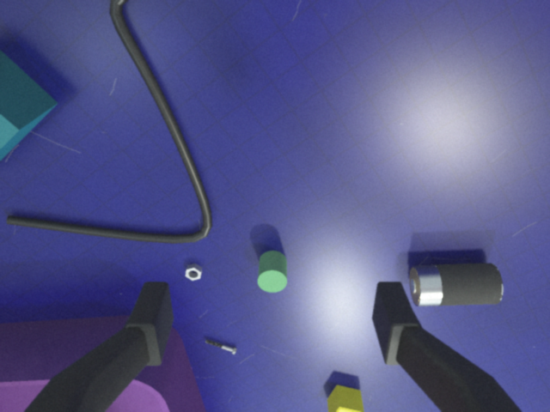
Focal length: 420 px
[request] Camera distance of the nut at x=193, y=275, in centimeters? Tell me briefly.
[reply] About 28.3 centimeters.
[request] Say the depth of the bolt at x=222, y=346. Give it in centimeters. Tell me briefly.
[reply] Depth: 32 centimeters.
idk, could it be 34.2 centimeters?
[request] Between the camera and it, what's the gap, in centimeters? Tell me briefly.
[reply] 32 centimeters from the camera.
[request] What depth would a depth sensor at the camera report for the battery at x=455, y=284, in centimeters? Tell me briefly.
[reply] About 25.6 centimeters from the camera.
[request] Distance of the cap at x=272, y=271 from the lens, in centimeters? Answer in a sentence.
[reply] It's roughly 25.7 centimeters from the lens.
